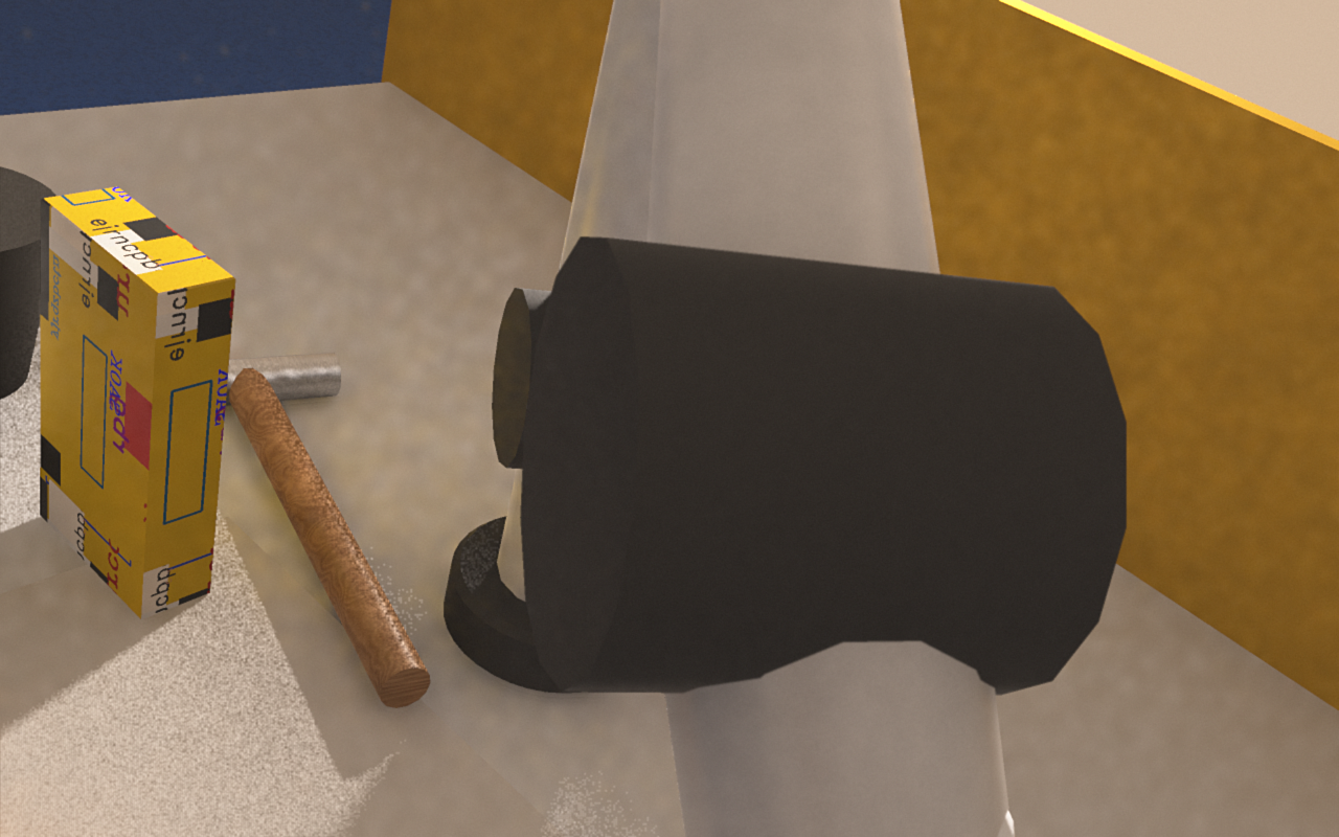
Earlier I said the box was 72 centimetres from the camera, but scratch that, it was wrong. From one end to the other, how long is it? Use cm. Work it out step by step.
Depth ≈ 66.8 cm
Opposite edges: (136, 614), (138, 203)
Size in the image = √((138 - 136)² + (614 - 203)²) = 411 px
Focal length ≈ 1440 px
Physical size = depth × size in the image / focal length = 66.8 × 411 / 1440 = 19.1 cm
